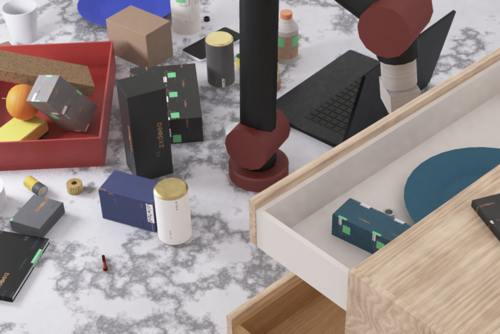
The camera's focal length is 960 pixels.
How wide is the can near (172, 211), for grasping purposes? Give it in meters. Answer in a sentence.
Edge to edge, the can near (172, 211) spans 0.06m.
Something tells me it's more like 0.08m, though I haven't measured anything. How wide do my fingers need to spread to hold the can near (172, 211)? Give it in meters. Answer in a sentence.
Edge to edge, the can near (172, 211) spans 0.06m.
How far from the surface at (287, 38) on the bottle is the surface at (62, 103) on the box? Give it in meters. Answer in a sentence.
Between the surface at (62, 103) on the box and the surface at (287, 38) on the bottle, the distance is 0.59m.
